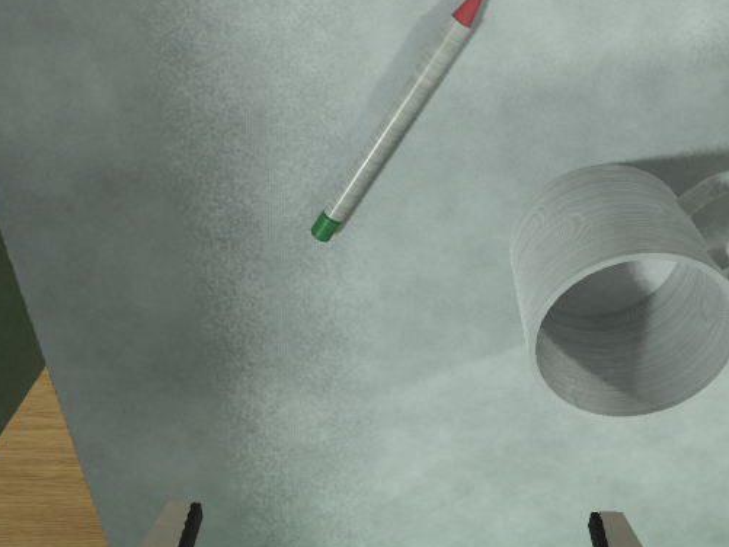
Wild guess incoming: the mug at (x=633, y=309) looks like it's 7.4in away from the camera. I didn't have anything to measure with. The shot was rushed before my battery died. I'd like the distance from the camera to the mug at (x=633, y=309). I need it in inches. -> 15.2
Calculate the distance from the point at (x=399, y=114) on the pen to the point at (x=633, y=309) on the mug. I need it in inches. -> 6.4
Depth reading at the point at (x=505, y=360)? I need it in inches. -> 16.5
